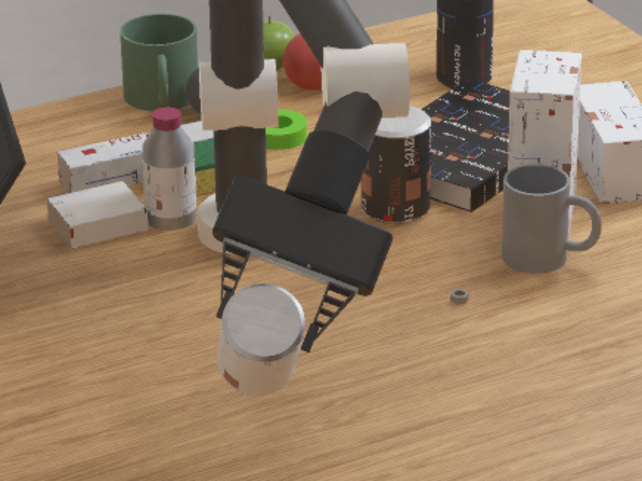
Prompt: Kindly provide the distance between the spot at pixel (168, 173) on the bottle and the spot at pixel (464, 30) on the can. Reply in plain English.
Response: The straight-line distance between the spot at pixel (168, 173) on the bottle and the spot at pixel (464, 30) on the can is 0.46m.

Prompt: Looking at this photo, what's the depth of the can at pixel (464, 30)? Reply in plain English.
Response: The can at pixel (464, 30) has a depth from the camera of 3.01m.

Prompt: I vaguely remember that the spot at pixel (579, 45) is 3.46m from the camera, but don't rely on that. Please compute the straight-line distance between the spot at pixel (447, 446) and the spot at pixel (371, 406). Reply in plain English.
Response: A string stretched from the spot at pixel (447, 446) to the spot at pixel (371, 406) would measure 0.1m.

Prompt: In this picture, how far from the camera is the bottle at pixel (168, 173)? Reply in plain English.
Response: Relative to the camera, the bottle at pixel (168, 173) sits at a depth of 2.73m.

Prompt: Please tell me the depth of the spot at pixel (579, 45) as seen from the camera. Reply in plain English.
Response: The distance between the lens and the spot at pixel (579, 45) is 3.16m.

